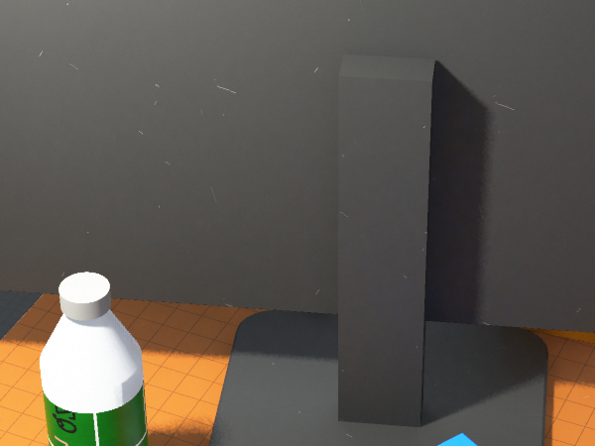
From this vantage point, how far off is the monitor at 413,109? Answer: about 46.9 in
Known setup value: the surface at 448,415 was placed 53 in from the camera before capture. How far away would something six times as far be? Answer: 318 in
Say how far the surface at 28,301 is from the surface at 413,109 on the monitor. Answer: about 58.7 in
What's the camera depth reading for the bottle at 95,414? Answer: about 47.6 in
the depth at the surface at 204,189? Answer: about 50.3 in
